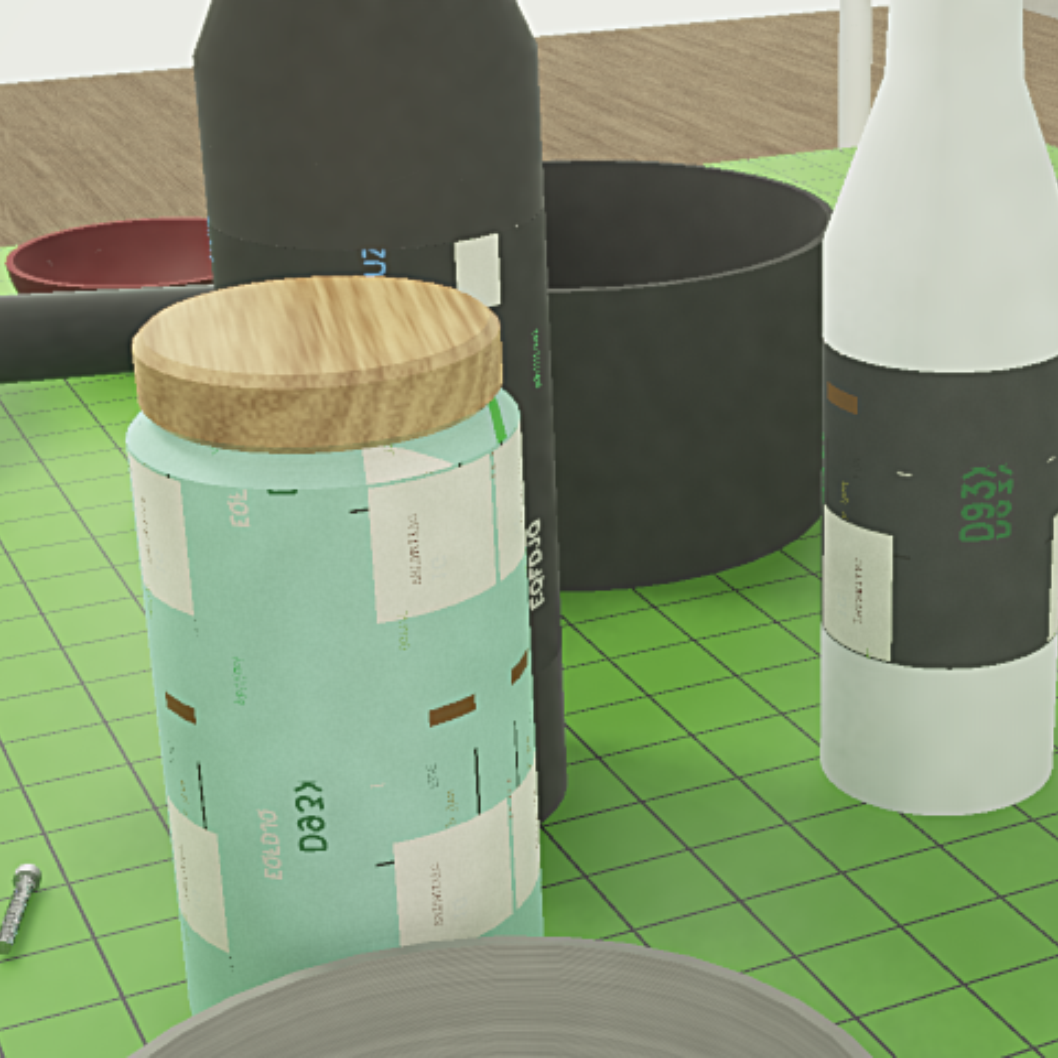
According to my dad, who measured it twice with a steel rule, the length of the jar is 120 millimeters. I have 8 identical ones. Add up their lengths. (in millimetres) 960
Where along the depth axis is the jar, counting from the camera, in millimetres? 383
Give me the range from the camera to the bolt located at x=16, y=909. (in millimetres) 472
